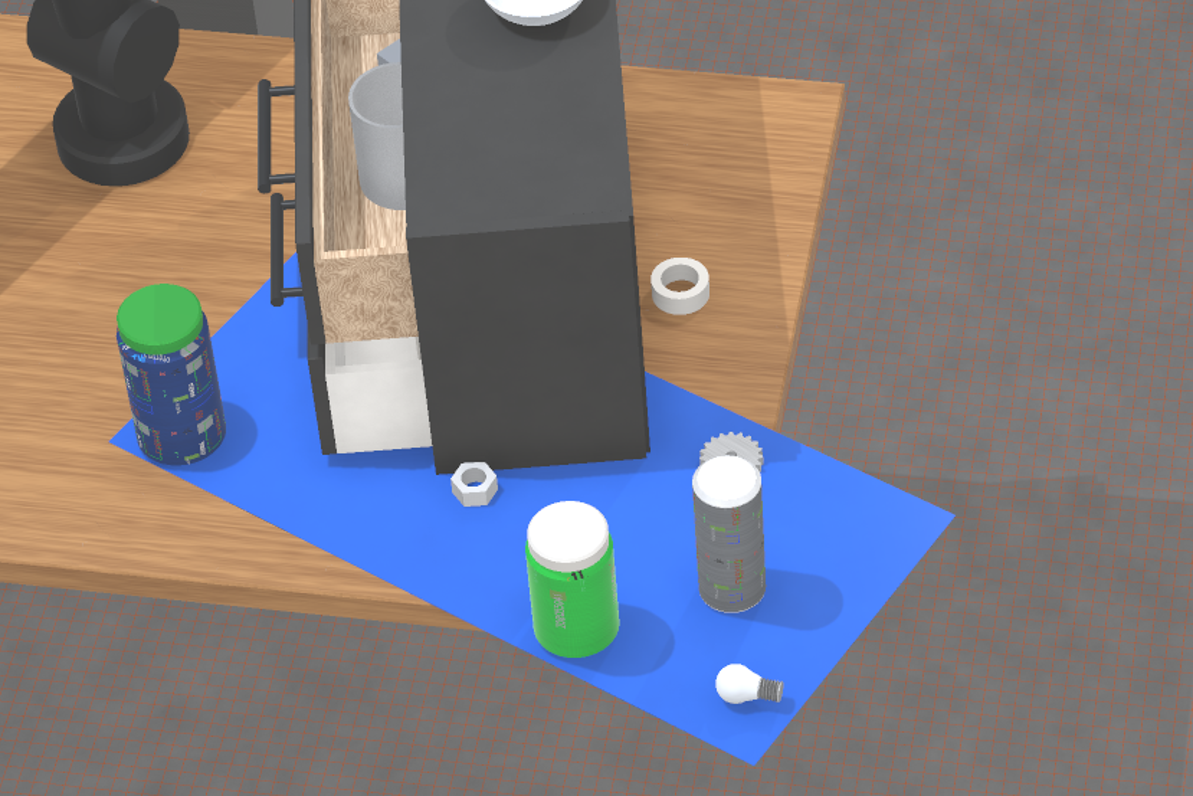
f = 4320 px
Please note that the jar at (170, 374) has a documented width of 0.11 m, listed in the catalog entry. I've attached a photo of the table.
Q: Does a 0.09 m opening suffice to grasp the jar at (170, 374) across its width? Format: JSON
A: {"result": false}
